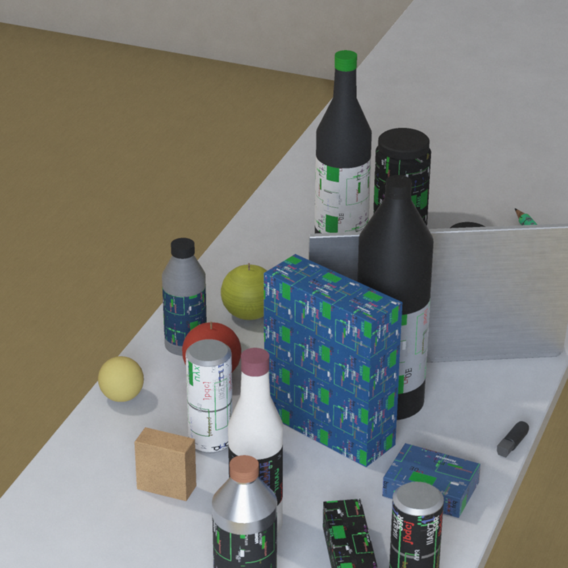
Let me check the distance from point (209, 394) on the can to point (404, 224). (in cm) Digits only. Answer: 30
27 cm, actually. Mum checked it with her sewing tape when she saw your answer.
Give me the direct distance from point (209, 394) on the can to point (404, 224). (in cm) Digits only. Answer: 27
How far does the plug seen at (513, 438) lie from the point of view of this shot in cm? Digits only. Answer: 186
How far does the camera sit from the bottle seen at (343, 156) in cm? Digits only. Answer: 211
